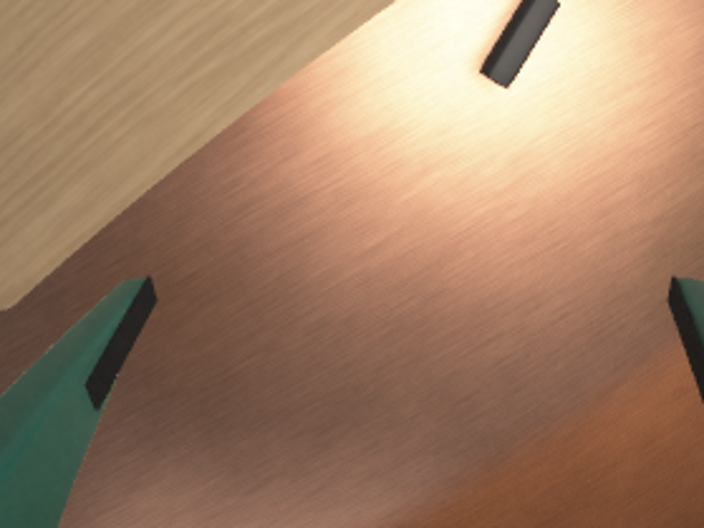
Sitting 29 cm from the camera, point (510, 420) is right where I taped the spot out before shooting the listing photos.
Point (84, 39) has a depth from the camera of 22.1 cm.
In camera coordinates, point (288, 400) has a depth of 27.3 cm.
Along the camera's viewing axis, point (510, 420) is 29 cm out.
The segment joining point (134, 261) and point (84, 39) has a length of 7.4 cm.
